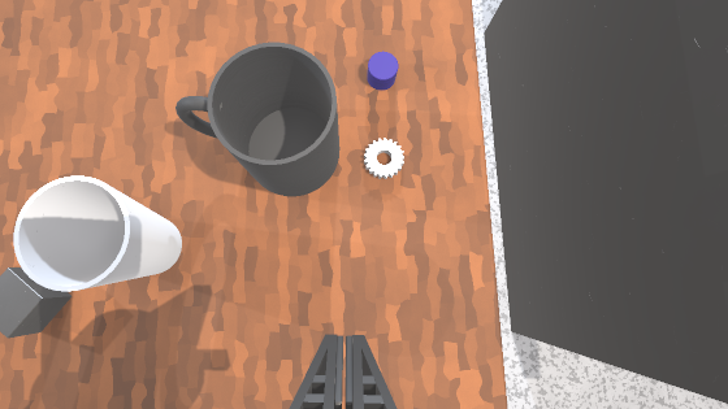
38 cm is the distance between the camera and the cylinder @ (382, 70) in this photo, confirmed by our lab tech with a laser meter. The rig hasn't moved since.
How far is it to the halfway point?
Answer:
19 cm.
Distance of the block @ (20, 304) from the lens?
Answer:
Approx. 32.4 cm.
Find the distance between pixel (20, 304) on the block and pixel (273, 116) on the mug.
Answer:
Approx. 24.3 cm.
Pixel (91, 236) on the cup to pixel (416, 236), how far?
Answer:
Approx. 25.3 cm.
